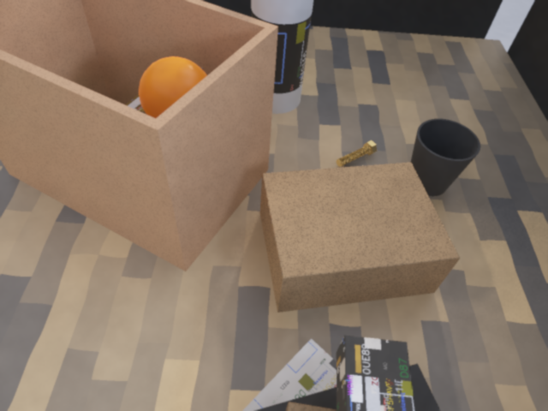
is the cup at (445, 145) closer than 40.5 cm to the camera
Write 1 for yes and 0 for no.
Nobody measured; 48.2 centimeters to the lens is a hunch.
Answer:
0
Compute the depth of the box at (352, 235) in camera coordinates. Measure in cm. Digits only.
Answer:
45.7
